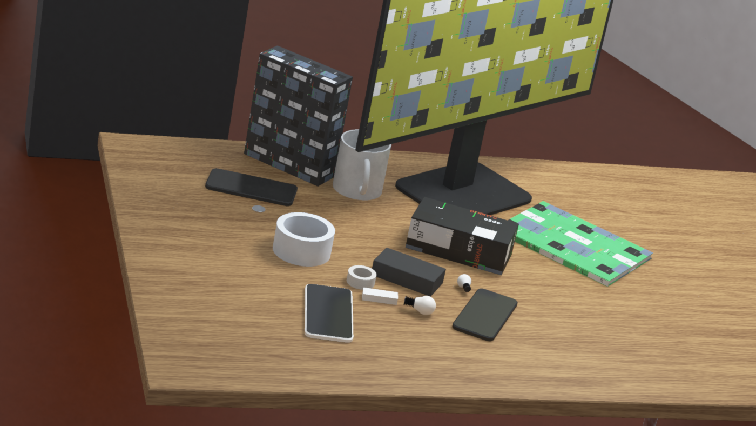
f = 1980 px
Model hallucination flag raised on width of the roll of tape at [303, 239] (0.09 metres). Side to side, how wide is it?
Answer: About 0.1 metres.
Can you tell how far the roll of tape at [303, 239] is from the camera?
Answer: About 3.27 metres.
